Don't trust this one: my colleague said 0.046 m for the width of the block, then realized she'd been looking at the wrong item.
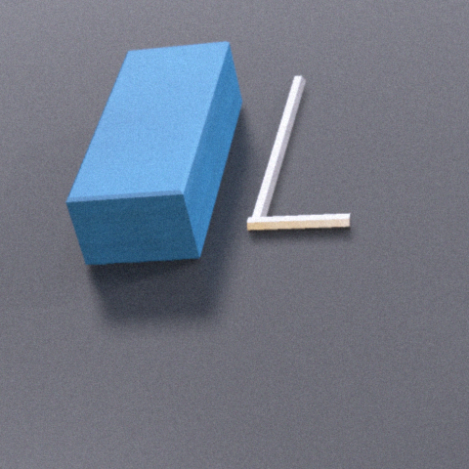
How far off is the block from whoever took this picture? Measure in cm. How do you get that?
Physical size ≈ 4.0 cm
Endpoints: (93, 135), (223, 171)
Size in pixels = √((223 − 93)² + (171 − 135)²) = 135 px
Focal length ≈ 1420 px
Distance from the camera = focal length × physical size / size in pixels = 1420 × 4.0 / 135 = 42.1 cm
